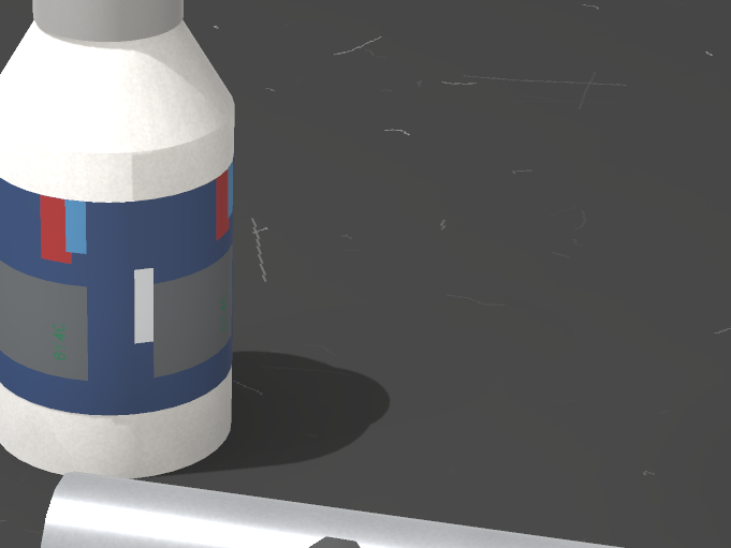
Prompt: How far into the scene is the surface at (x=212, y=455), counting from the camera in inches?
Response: 24.1 in

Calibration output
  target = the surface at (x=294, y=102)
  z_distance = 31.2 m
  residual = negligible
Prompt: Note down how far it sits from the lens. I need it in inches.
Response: 31.2 m can't be right. It looks like about 31.2 in.

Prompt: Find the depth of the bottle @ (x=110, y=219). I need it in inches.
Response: 22.7 in

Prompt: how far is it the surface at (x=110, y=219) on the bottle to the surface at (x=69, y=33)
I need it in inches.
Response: 1.5 in

